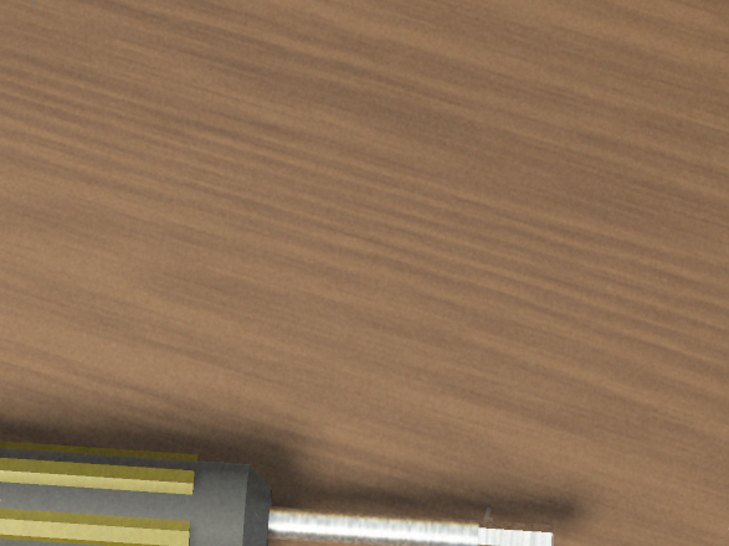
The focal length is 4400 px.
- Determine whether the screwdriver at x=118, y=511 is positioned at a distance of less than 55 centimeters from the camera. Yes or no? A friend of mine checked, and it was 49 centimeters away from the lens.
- yes
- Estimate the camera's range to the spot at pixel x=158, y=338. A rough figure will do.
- 51 centimeters
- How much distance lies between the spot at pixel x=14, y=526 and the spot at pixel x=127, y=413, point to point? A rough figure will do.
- 2 centimeters
